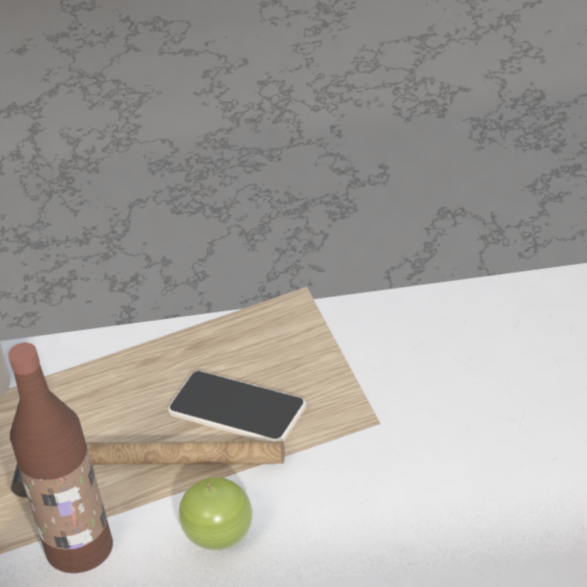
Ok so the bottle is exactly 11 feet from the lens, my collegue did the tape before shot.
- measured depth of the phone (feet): 12
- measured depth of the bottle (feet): 11
